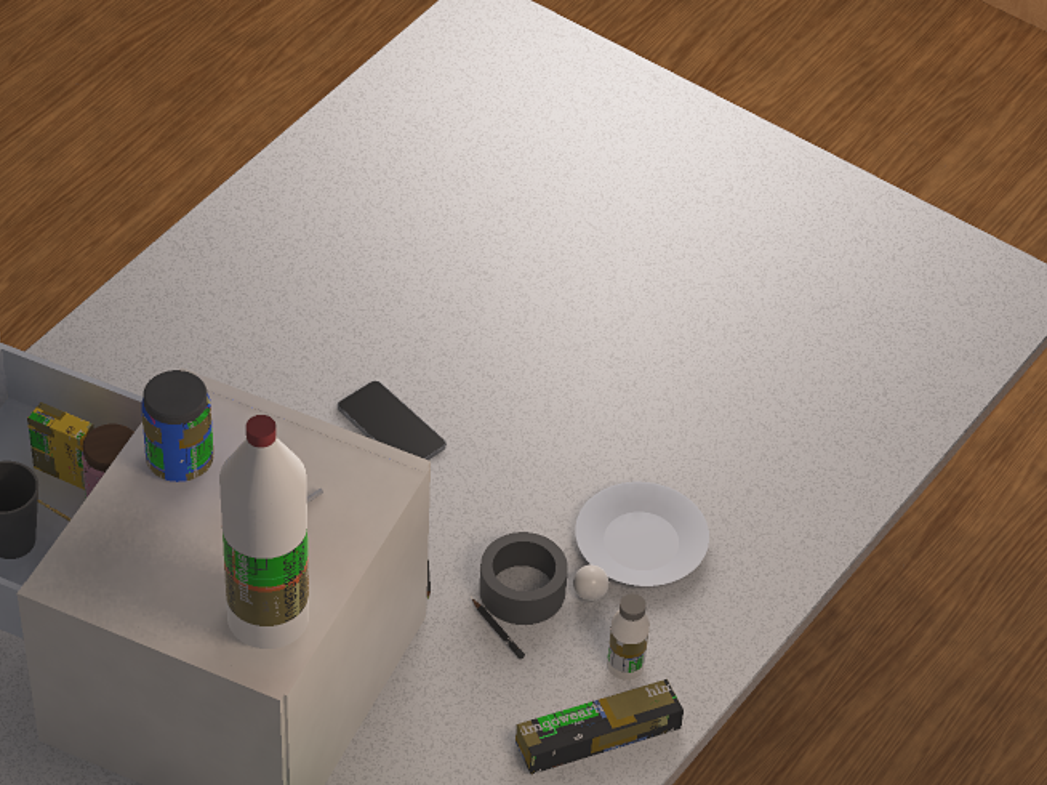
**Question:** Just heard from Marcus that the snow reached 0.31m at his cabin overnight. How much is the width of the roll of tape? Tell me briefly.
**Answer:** Somewhere near 0.1m.

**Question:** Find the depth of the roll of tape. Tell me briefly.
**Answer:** Looks like 3.45m.

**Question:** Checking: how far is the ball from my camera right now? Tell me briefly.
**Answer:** Close to 3.4m.

